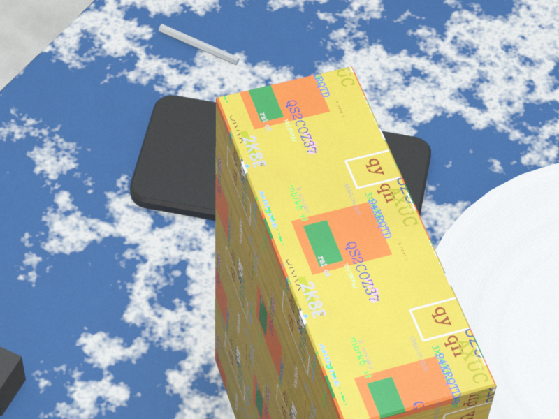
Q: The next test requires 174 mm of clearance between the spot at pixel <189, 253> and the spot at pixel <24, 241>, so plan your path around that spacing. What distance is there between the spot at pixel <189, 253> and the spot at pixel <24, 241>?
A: about 82 mm
